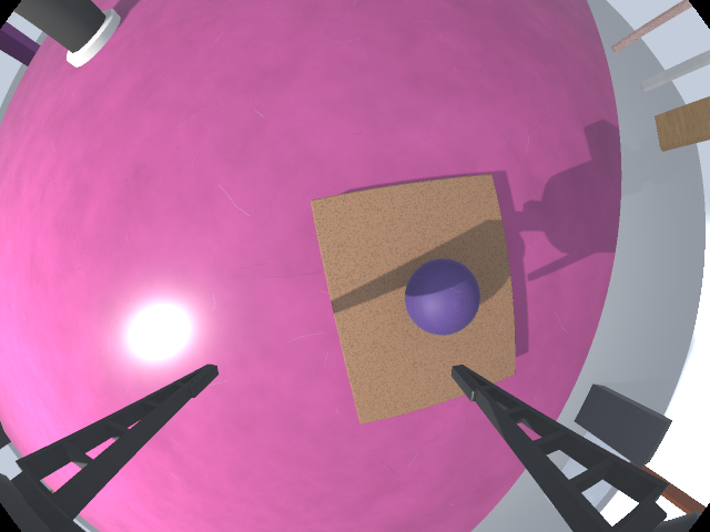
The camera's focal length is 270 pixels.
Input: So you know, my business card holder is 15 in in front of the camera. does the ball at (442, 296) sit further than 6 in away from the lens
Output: nope
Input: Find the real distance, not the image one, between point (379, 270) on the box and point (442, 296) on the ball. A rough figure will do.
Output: 2 in
